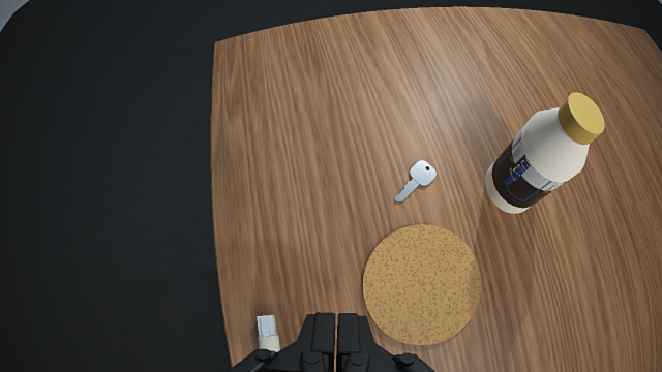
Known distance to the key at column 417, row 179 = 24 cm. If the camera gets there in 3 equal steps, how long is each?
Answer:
8 cm
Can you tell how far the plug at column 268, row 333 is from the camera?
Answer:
around 19.2 cm
